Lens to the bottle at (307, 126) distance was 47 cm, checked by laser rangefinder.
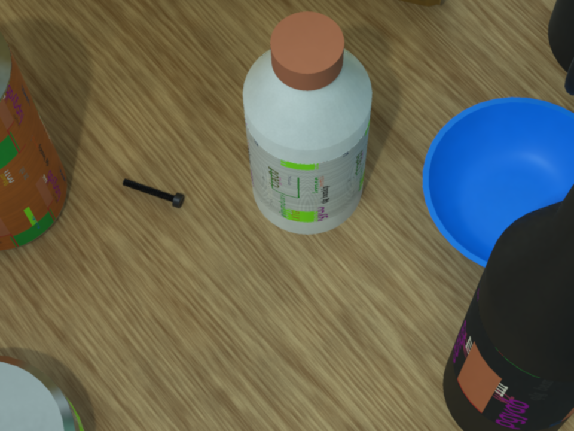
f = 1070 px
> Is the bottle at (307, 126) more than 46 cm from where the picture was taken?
yes
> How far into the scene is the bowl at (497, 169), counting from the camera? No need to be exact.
The camera depth at the bowl at (497, 169) is 57 cm.
